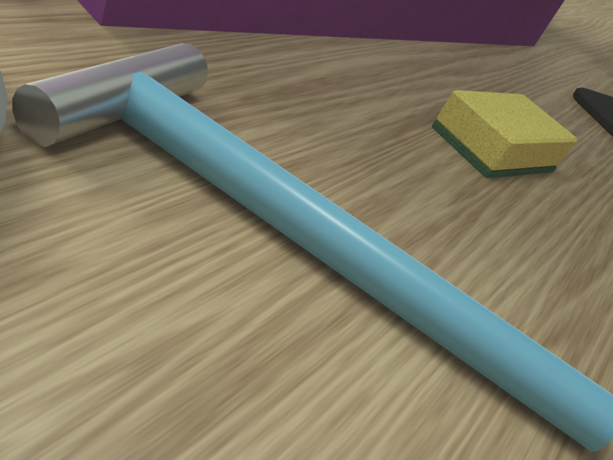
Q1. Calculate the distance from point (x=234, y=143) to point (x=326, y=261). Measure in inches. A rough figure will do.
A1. 3 inches

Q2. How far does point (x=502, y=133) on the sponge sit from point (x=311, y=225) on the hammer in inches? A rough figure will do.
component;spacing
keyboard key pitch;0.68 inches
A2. 8 inches

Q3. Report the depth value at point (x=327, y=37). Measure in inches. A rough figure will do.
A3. 21 inches

